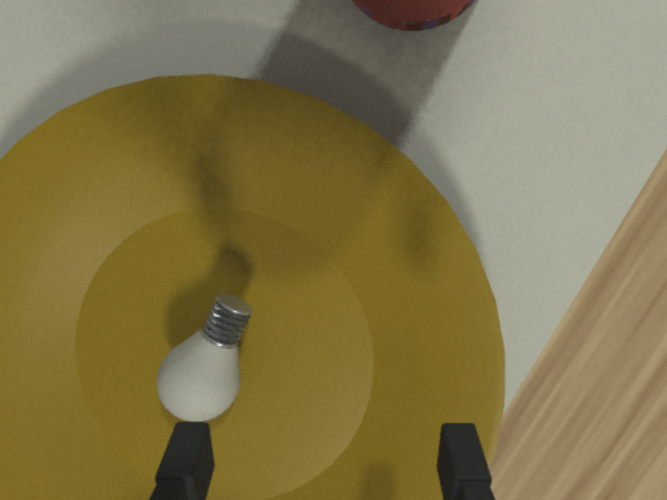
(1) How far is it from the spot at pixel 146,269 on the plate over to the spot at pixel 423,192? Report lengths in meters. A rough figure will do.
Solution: ~0.11 m
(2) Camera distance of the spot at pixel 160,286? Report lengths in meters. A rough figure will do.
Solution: ~0.2 m
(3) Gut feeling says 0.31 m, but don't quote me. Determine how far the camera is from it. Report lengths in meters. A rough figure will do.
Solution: ~0.2 m
